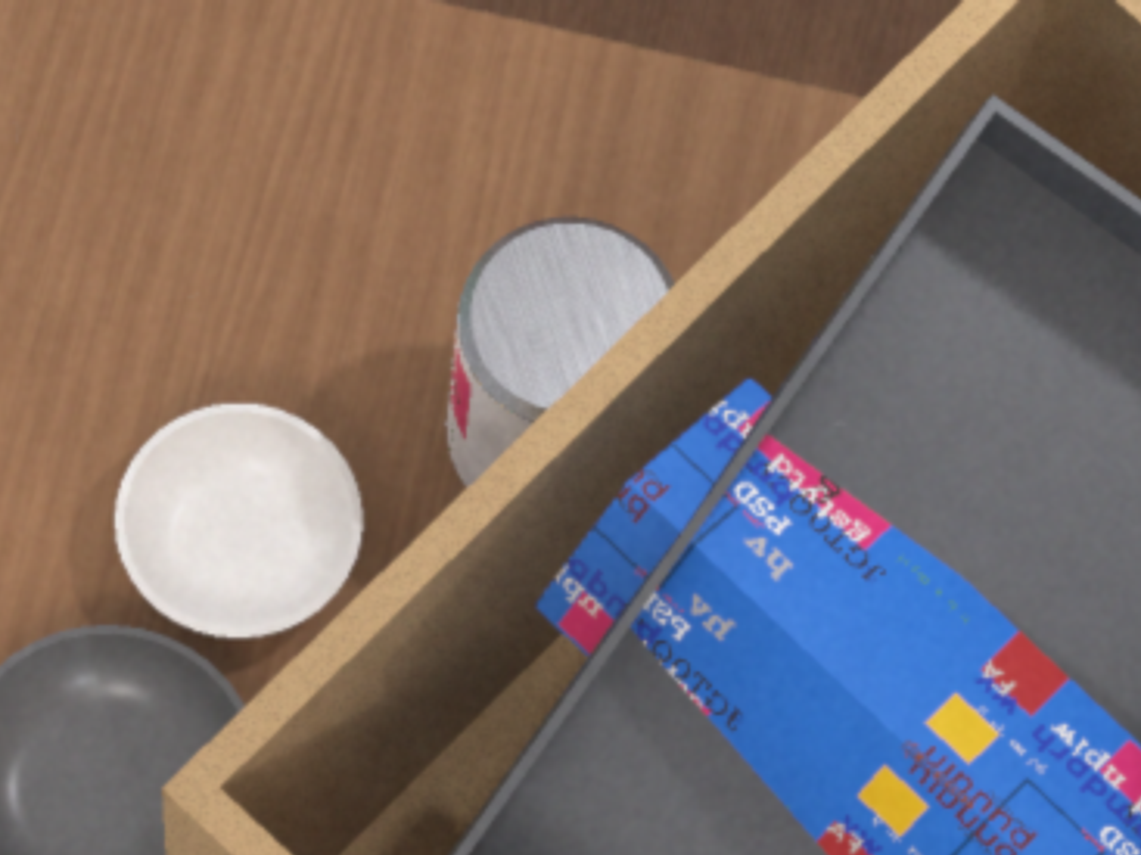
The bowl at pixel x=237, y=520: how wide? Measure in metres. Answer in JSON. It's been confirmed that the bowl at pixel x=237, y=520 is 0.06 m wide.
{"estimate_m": 0.06}

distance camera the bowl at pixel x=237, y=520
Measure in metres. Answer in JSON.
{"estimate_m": 1.32}

